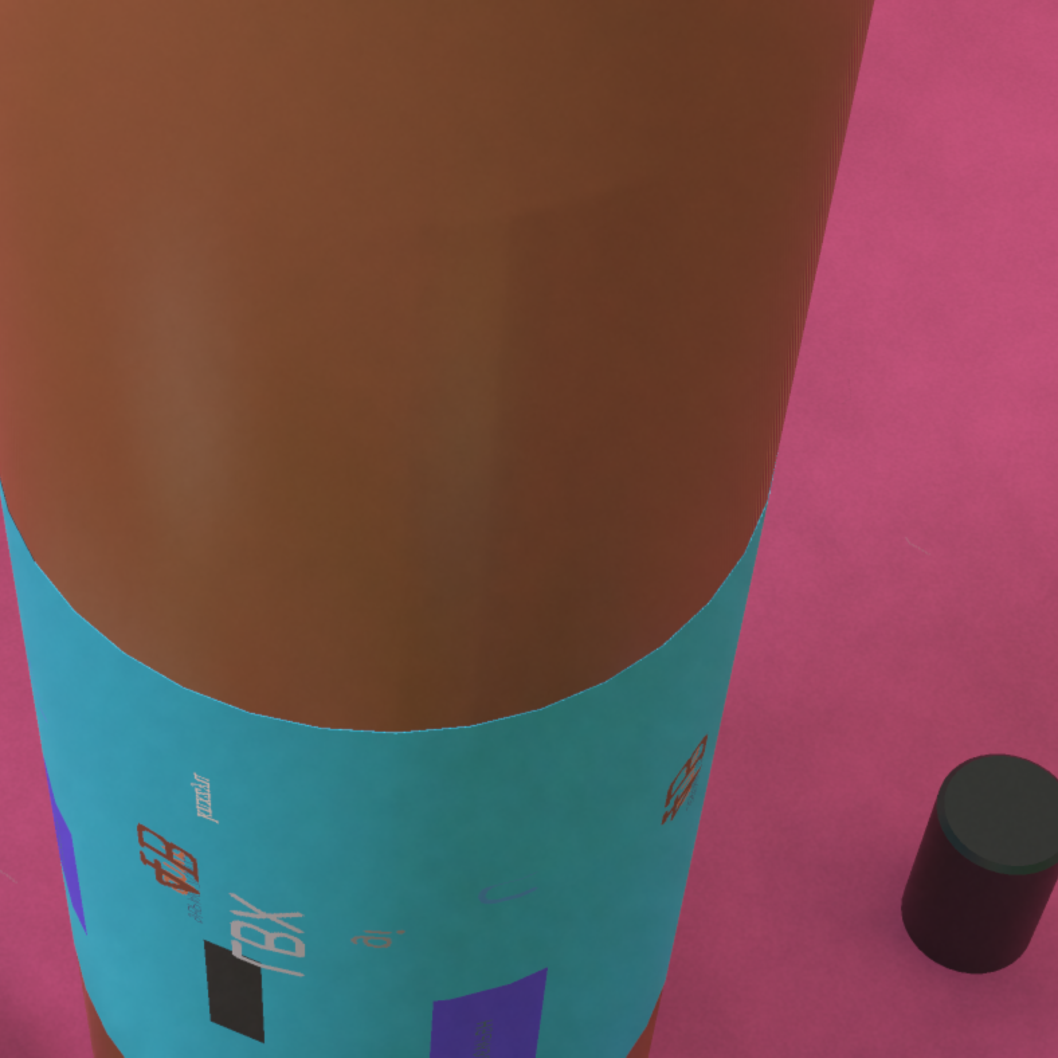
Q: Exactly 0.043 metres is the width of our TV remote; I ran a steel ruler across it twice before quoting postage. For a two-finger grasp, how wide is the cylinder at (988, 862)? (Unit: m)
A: 0.021
